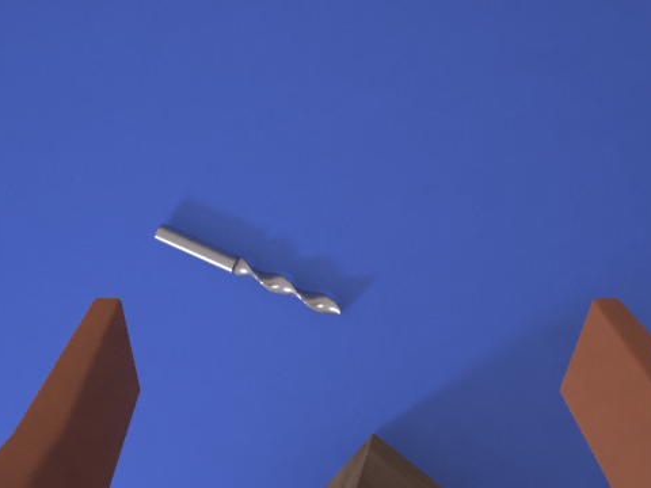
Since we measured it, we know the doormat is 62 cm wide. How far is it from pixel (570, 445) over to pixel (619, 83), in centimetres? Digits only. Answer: 9.6
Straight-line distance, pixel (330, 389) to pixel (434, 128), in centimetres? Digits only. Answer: 8.3
